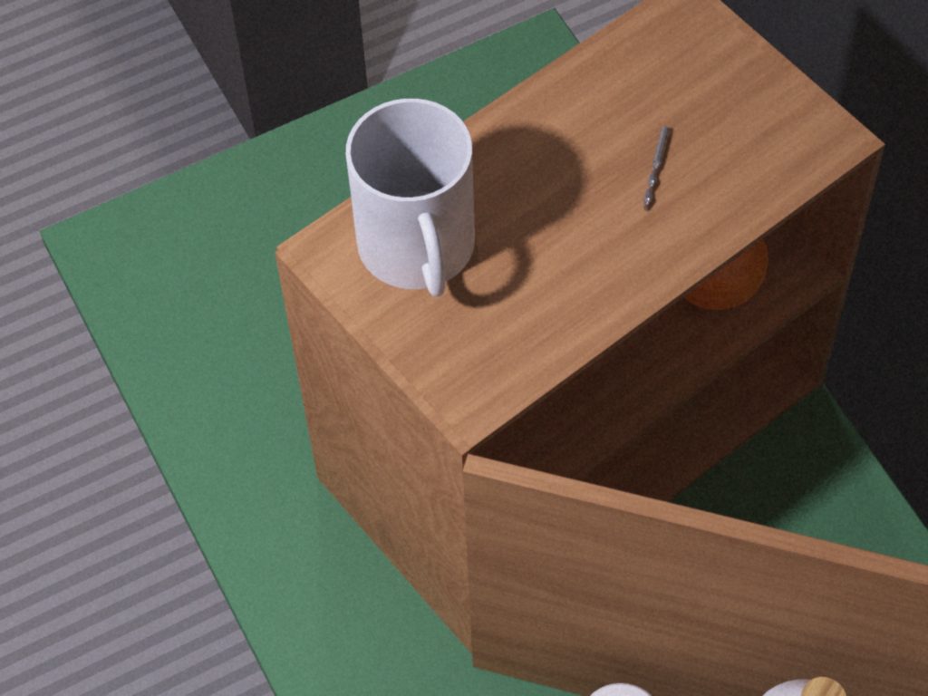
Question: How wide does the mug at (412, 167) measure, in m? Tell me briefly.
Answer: roughly 0.08 meters

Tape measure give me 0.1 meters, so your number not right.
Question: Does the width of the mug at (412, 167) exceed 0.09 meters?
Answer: yep

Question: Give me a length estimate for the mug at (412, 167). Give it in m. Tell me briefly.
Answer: It's 0.16 meters long.

